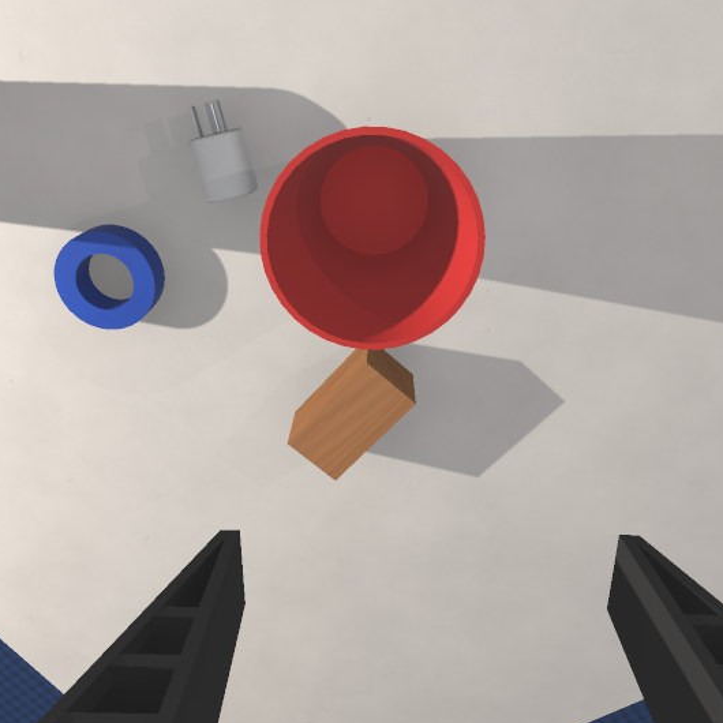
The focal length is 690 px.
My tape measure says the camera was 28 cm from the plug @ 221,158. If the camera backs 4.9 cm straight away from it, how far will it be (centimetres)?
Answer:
32.9
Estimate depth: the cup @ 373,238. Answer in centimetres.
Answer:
31.2
